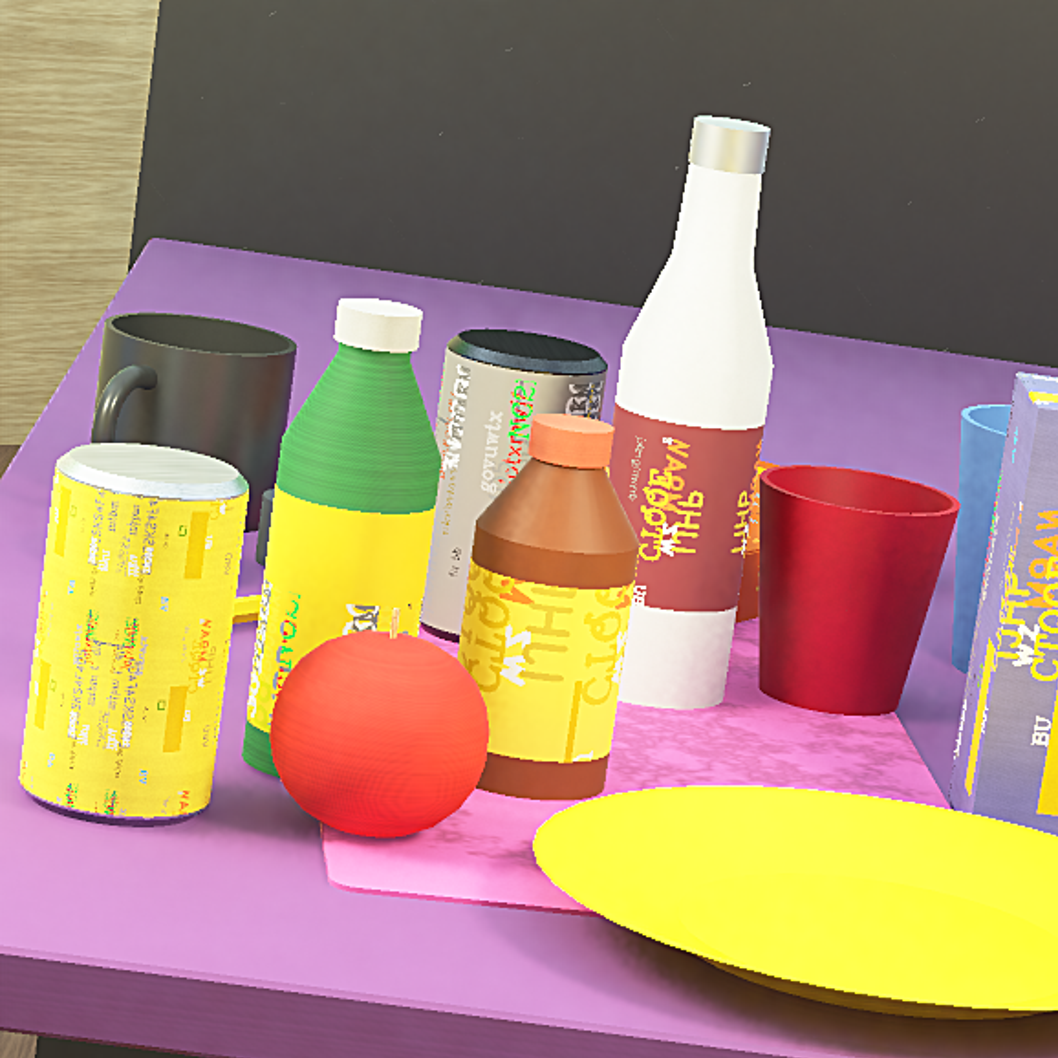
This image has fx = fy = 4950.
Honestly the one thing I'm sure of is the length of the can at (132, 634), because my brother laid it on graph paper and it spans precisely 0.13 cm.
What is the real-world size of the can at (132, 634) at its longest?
I think there's been a mix-up: it looks like 0.13 m, not 0.13 cm.
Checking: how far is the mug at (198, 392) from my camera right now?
Approximately 2.13 m.
